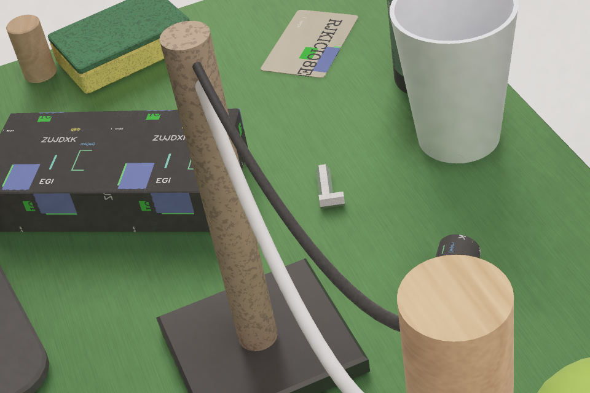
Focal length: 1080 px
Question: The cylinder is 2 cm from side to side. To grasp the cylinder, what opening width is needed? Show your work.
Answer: Actual size ≈ 2.0 cm (as stated)
There's nothing to calculate: the width is 2.0 cm.
